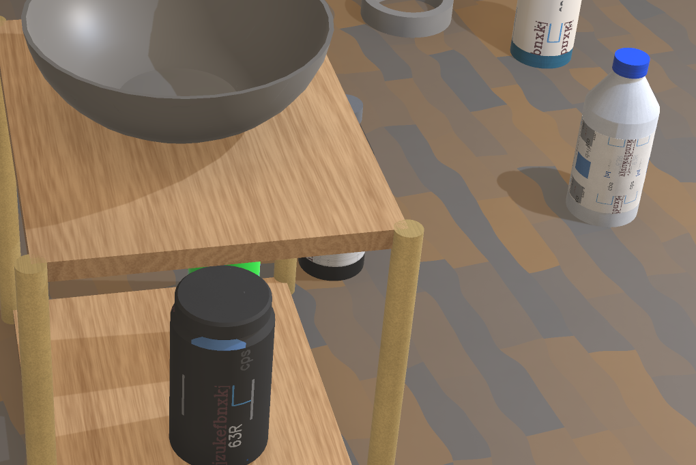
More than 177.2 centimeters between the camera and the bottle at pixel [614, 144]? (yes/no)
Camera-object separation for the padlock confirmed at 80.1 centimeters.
no
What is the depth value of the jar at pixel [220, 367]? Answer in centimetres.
105 centimeters
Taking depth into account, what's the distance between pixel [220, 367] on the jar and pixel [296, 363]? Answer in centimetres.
17 centimeters
